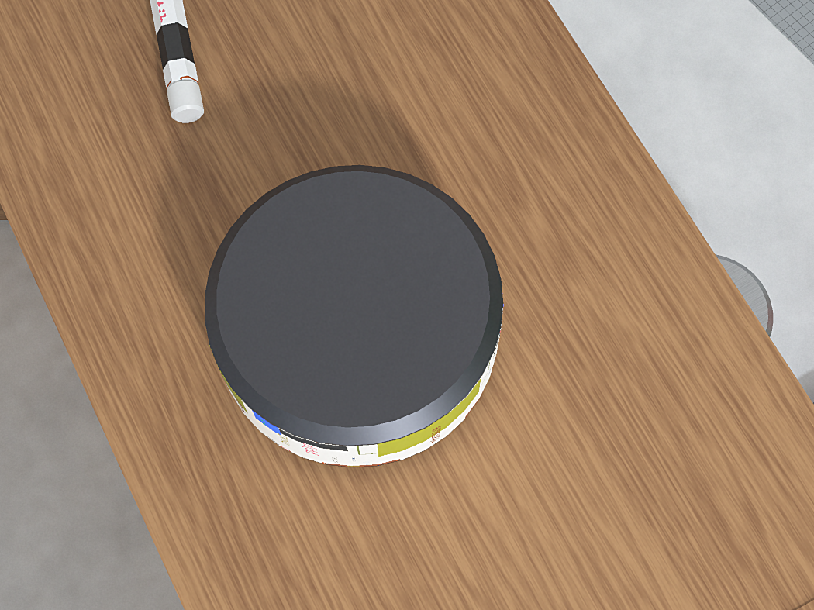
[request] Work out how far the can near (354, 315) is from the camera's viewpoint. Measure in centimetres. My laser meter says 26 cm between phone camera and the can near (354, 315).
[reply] The z-distance from the camera to the can near (354, 315) is 26 cm.
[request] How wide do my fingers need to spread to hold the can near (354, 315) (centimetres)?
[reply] The true width of the can near (354, 315) is 6.2 cm.
